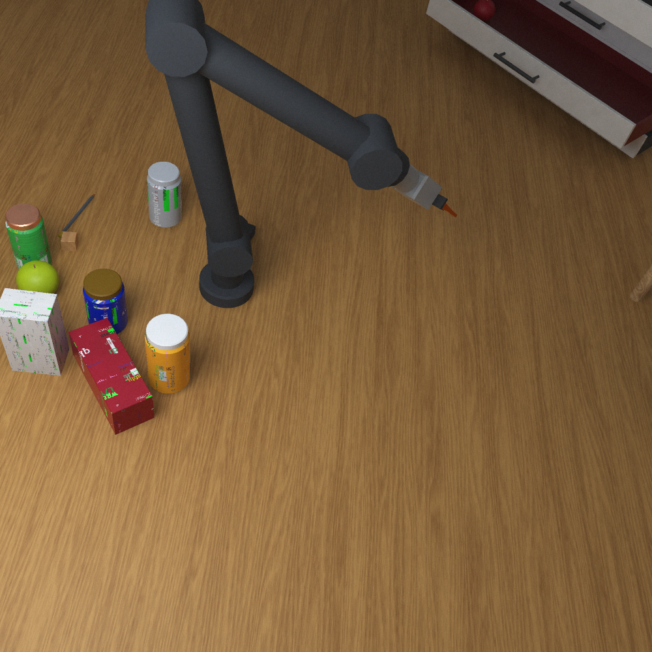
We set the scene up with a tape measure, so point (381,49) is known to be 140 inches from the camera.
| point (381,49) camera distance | 140 inches |
